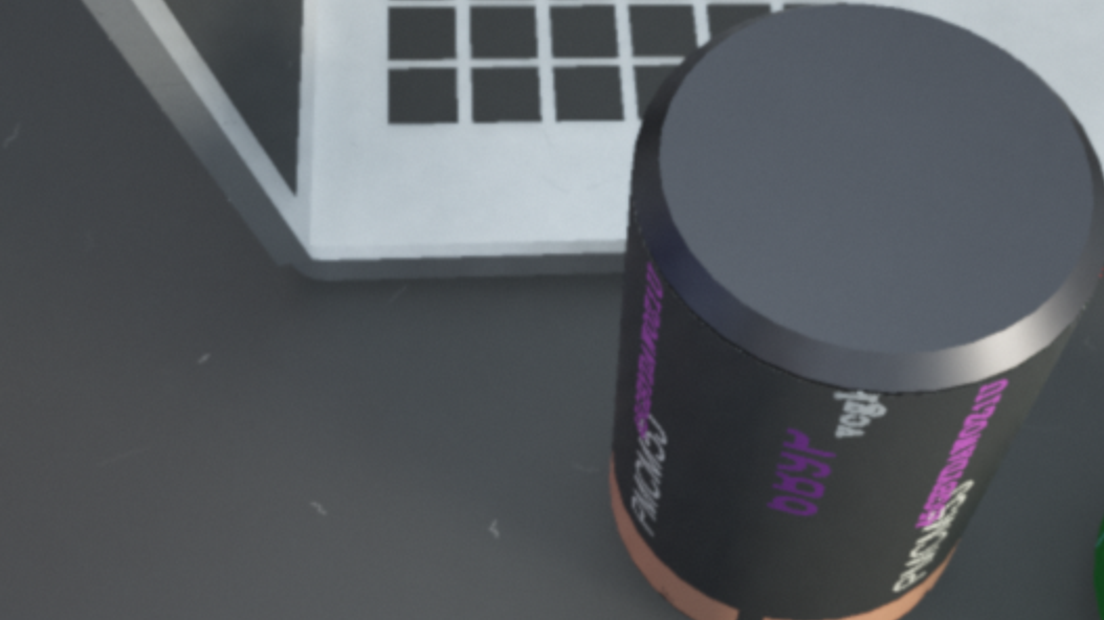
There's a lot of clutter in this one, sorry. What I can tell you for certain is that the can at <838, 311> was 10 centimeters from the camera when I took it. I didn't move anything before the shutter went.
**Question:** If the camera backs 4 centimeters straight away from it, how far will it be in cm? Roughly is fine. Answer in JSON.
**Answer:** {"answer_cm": 14}

